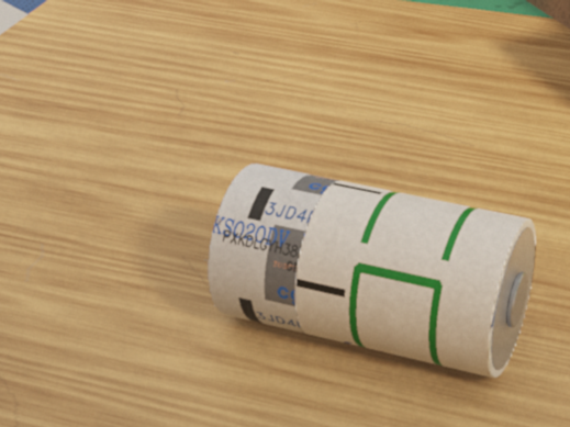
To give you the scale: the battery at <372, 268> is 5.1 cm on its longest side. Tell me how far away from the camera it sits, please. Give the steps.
True span = 5.1 cm (from the question)
Endpoints: (211, 237), (527, 301)
Span in the image = sqrt((527 - 211)^2 + (301 - 237)^2) = 322 px
Focal length: about 1460 px
Depth = focal length * true span / span in the image = 1460 * 5.1 / 322 = 23.1 cm
